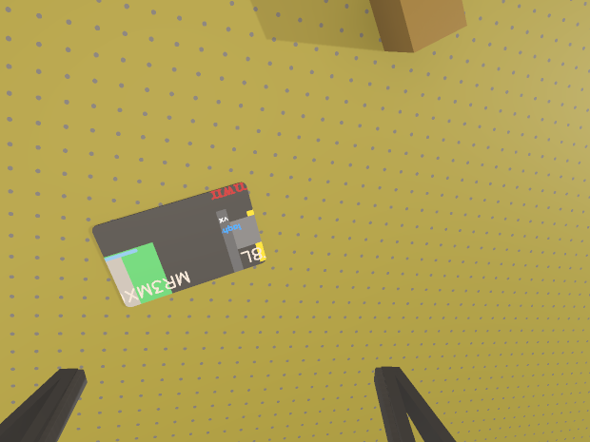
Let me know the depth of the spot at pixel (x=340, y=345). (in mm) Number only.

317

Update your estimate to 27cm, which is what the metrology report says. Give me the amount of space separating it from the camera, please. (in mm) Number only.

270

